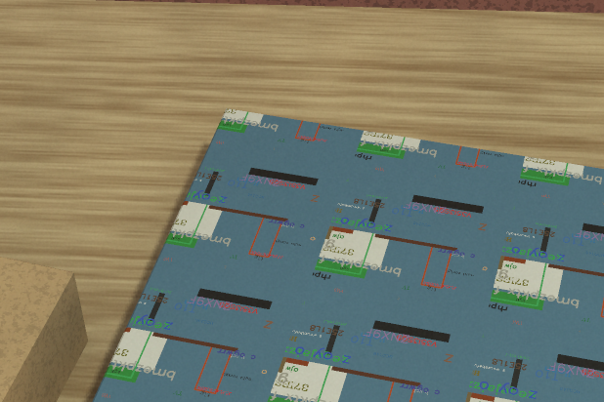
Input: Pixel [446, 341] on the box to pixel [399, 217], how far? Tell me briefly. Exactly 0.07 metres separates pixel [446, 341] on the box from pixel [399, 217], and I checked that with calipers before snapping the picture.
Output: A string stretched from pixel [446, 341] on the box to pixel [399, 217] would measure 0.07 metres.
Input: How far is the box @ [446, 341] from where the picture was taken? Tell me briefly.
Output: The distance from the camera to the box @ [446, 341] is 0.581 metres.
